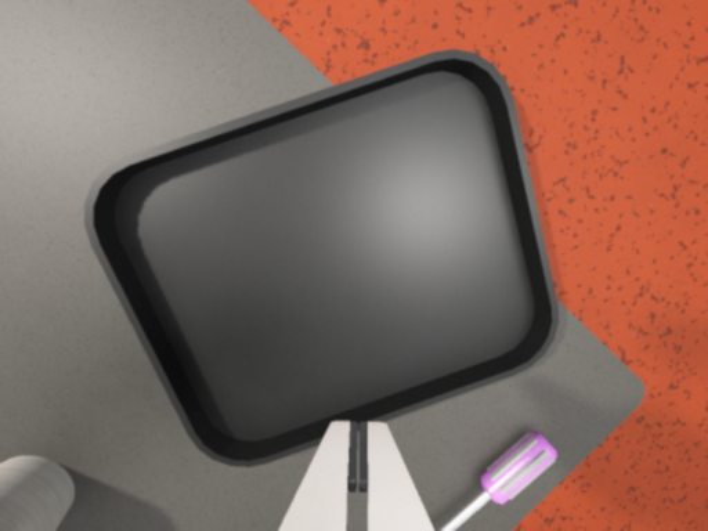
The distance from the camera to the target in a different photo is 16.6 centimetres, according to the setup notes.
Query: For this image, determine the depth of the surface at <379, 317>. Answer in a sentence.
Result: It's 23.8 centimetres away.
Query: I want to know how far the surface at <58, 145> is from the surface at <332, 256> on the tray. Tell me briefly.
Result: Roughly 18.1 centimetres.
